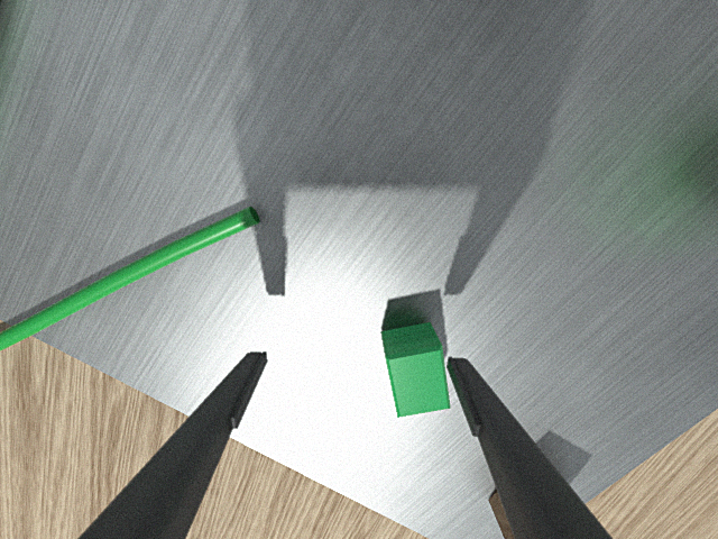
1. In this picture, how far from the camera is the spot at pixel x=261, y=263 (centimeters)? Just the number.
11.2
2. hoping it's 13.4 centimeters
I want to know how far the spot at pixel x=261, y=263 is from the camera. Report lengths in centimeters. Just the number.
11.2
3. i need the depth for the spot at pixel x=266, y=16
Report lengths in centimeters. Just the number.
8.8
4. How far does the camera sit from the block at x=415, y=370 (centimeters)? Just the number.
10.6
